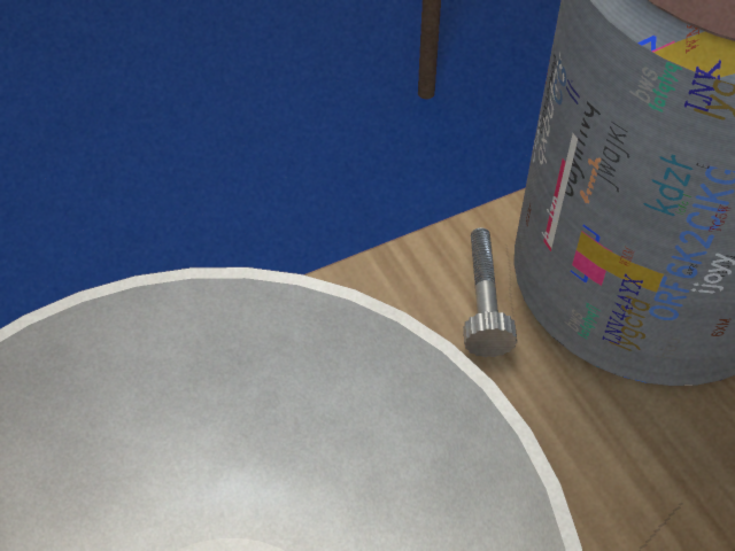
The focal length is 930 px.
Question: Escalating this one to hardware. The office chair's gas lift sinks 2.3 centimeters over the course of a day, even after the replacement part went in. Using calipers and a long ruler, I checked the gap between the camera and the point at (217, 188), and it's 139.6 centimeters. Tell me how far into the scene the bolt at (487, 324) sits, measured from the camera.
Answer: 24.9 centimeters.

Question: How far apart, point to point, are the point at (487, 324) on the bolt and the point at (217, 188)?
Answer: 118.4 centimeters.

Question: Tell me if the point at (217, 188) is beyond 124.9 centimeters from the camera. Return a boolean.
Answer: True

